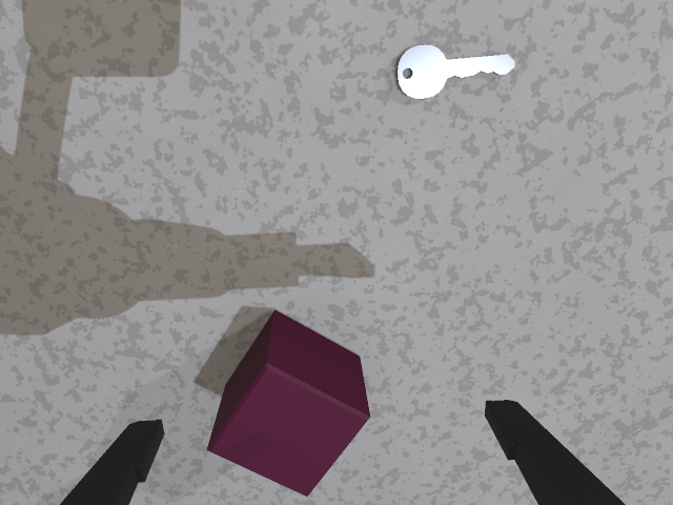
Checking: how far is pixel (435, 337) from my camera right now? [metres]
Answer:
Looks like 0.235 metres.
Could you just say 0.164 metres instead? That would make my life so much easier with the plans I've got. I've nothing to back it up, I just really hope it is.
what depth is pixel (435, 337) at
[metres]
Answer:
It's roughly 0.235 metres from the lens.
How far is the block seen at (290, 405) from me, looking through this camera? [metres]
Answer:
The block seen at (290, 405) sits about 0.188 metres away.
